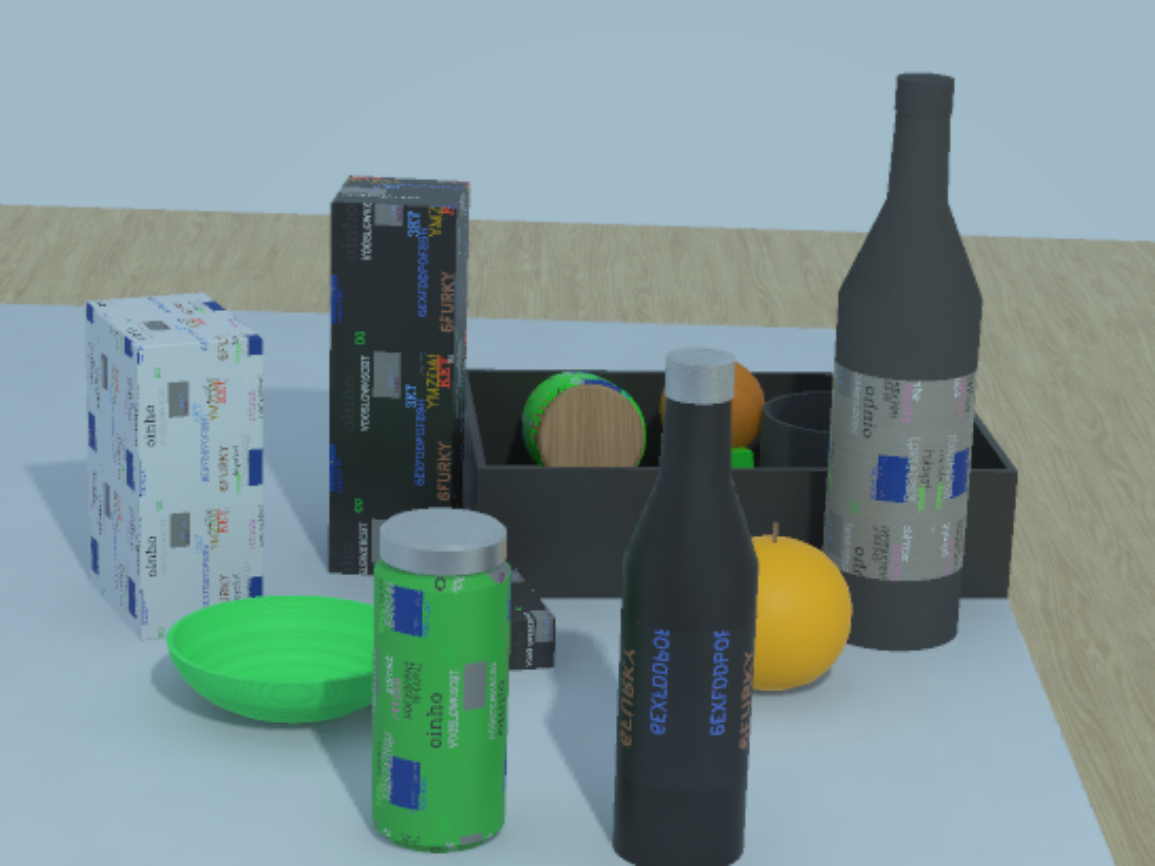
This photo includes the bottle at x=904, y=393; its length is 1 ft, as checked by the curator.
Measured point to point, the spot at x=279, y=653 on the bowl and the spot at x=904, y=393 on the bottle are 1.1 ft apart.
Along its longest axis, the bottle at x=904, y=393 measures 1 ft.
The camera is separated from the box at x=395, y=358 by 5.7 ft.
